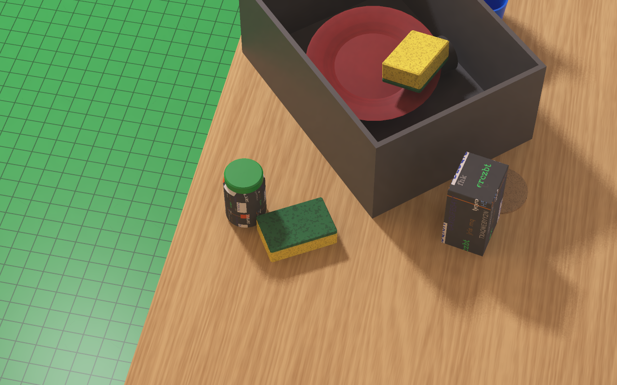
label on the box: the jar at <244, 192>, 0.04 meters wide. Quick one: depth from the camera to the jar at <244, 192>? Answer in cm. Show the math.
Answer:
Actual size = 4.0 cm (as stated)
Opposite edges: (224, 194), (265, 191)
Size in the image = sqrt((265 - 224)^2 + (194 - 191)^2) = 41 px
Focal length: about 1370 px
Distance = focal length * actual size / size in the image = 1370 * 4.0 / 41 = 133.7 cm
